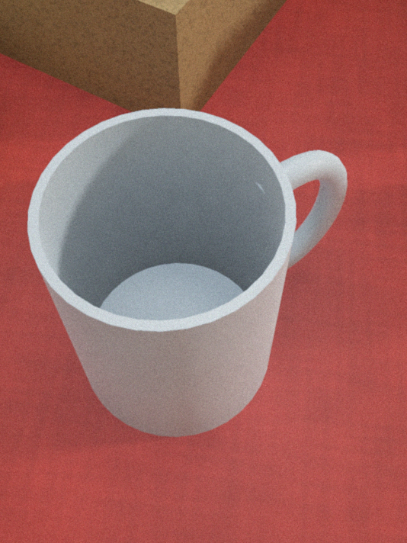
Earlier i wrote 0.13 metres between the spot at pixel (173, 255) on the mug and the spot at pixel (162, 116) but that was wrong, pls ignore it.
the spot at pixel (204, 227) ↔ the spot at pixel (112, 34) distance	0.11 metres
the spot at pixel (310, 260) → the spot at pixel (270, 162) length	0.11 metres
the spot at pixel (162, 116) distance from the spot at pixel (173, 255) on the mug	0.09 metres
